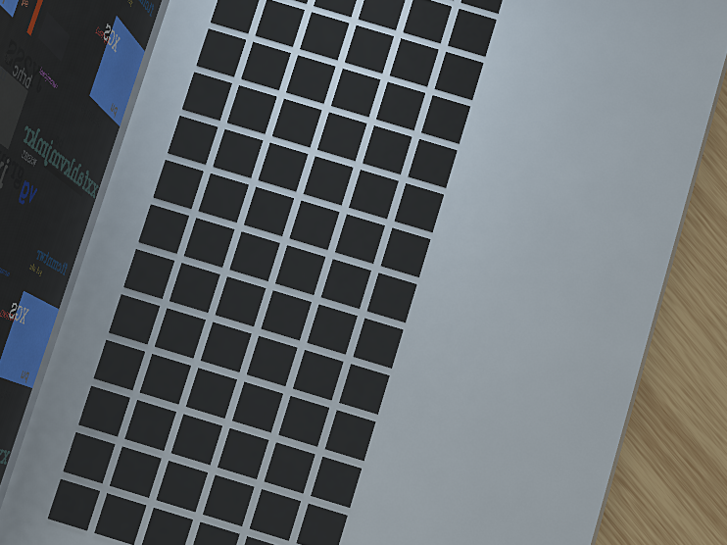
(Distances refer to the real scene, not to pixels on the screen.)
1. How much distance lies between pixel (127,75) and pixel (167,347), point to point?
around 0.107 m
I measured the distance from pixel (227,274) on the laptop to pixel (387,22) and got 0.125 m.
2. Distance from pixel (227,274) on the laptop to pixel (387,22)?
0.125 m
